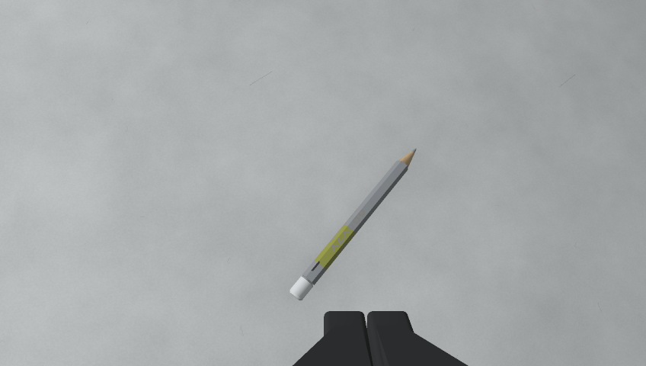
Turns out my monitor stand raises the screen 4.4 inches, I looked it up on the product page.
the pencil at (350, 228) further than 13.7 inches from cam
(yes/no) no
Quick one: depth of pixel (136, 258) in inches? approx. 8.6 inches
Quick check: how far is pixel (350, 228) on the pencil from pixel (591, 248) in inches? approx. 5.4 inches
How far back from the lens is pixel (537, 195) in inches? approx. 10 inches
